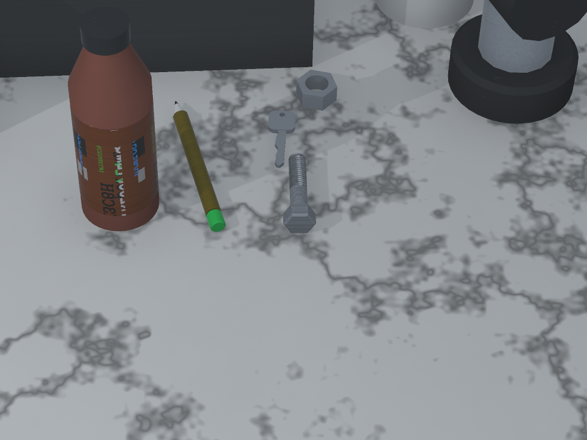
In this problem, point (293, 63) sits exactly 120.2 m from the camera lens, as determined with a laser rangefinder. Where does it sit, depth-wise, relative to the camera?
Roughly 120.2 cm. The 120.2 m figure must have the wrong number or unit.
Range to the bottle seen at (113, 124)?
About 102.3 cm
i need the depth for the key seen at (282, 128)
About 115.8 cm
